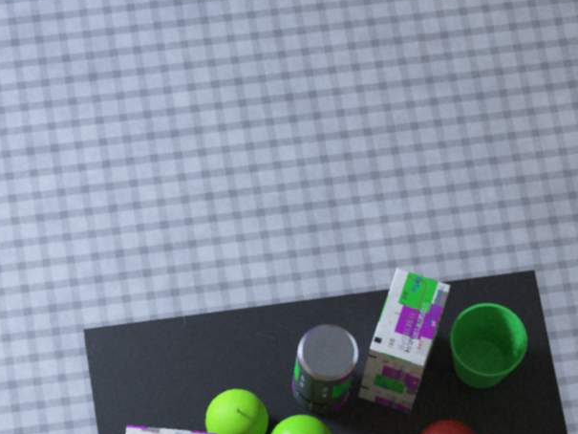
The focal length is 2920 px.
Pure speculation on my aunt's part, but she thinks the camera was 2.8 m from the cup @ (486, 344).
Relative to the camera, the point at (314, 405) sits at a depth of 3.29 m.
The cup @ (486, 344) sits 3.36 m from the camera.
